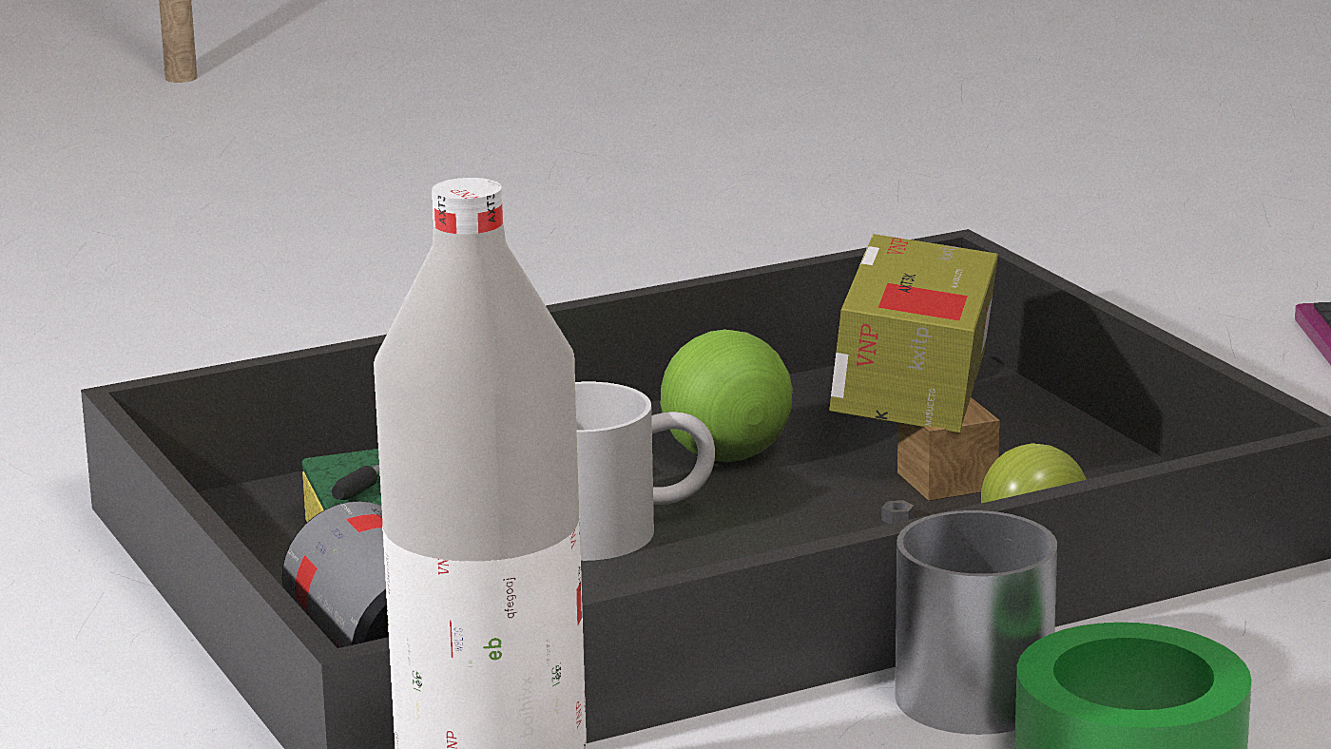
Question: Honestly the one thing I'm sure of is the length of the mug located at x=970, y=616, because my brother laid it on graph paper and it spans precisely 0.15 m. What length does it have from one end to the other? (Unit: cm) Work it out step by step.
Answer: Actual size ≈ 15.0 cm (as stated)
There's nothing to calculate: the length is 15.0 cm.
